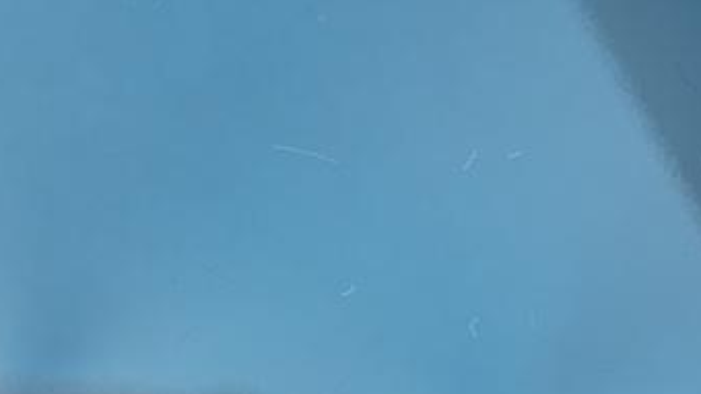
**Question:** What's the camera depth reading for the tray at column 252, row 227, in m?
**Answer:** Approximately 0.122 meters.

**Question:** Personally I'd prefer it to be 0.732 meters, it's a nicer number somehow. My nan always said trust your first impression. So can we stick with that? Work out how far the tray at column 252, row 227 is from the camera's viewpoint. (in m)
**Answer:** I'd estimate 0.122 meters.

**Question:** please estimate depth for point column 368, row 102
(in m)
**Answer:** 0.119 meters from the camera.

